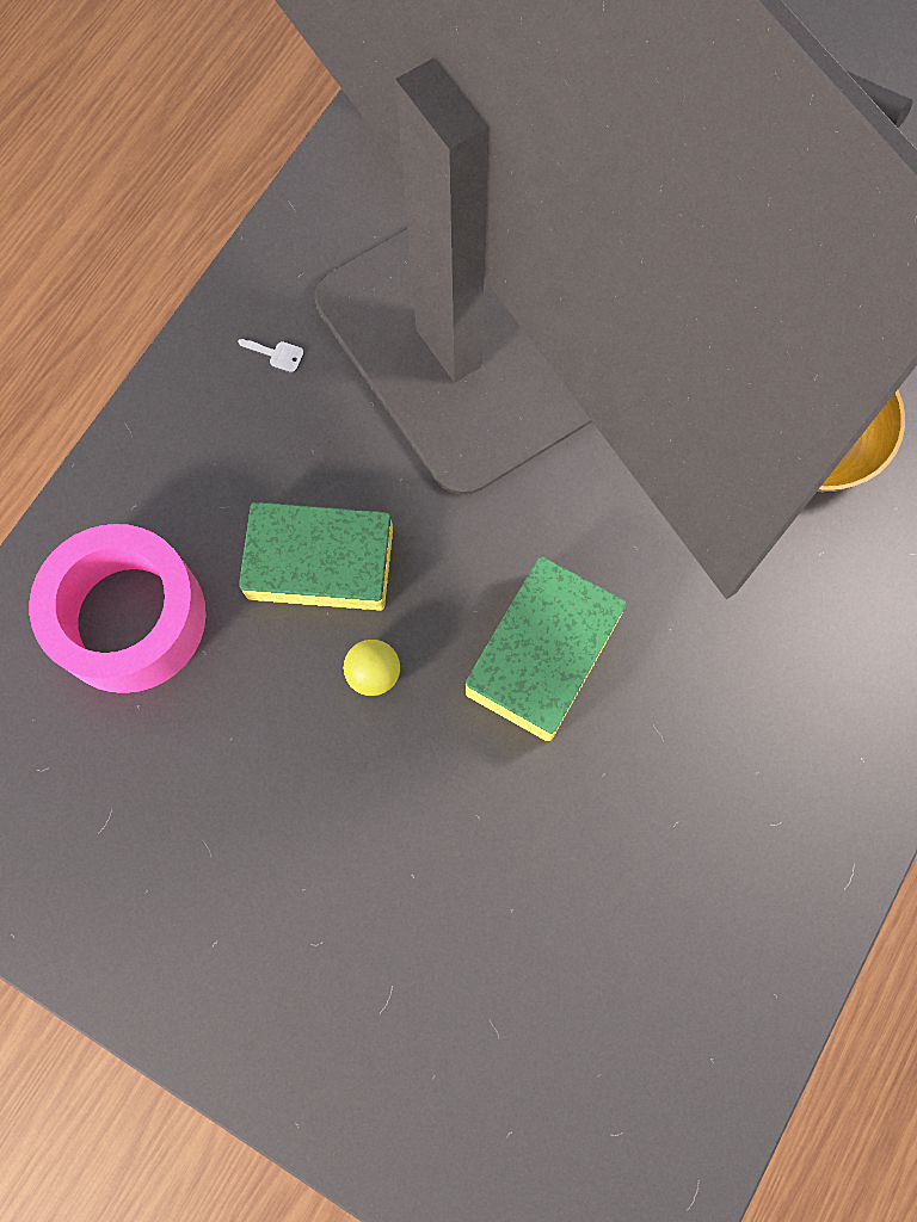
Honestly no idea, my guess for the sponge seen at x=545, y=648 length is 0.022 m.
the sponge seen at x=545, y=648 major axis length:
0.111 m
